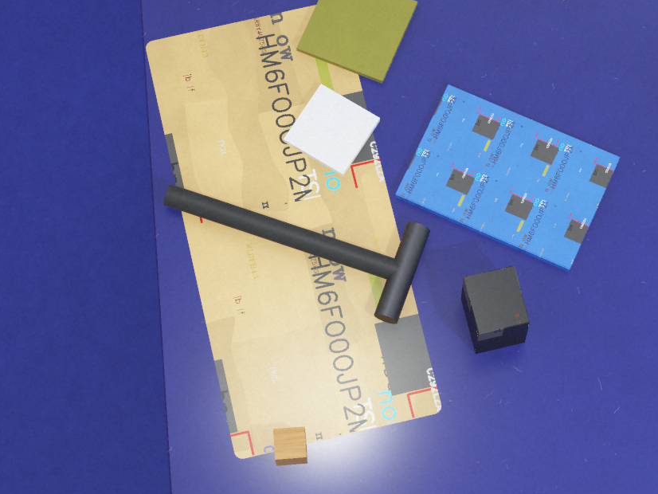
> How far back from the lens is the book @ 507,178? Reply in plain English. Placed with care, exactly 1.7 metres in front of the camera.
The answer is 1.7 metres.
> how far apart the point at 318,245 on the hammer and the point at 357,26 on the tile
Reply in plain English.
It comes to 0.2 metres.
